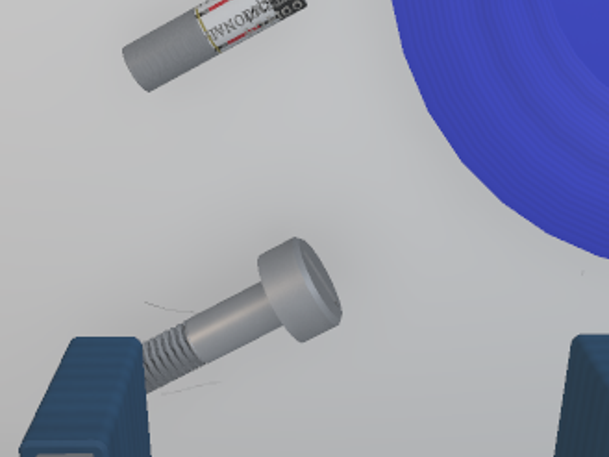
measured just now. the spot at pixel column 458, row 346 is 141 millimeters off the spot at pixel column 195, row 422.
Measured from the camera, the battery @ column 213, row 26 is 308 millimeters away.
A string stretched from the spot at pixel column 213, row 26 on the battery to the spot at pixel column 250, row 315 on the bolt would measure 126 millimeters.
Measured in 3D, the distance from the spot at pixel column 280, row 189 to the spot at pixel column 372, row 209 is 44 millimeters.
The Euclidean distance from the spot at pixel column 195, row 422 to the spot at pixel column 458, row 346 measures 141 millimeters.
